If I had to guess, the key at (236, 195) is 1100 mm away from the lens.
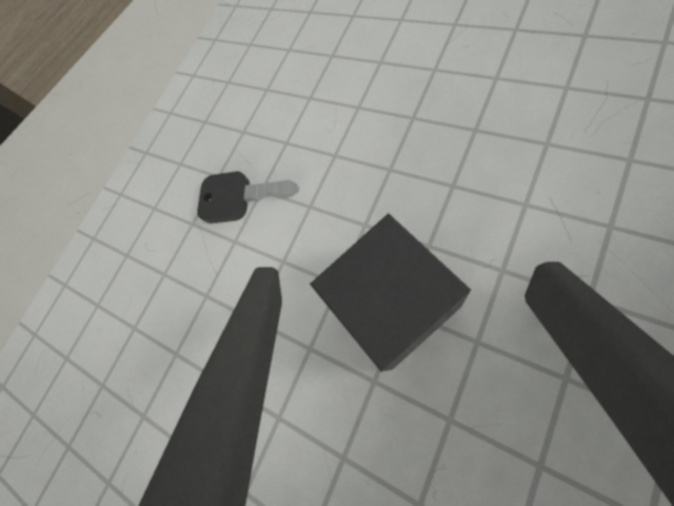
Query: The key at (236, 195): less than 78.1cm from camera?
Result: Yes.
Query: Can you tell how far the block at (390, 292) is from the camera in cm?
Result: 7.8cm.
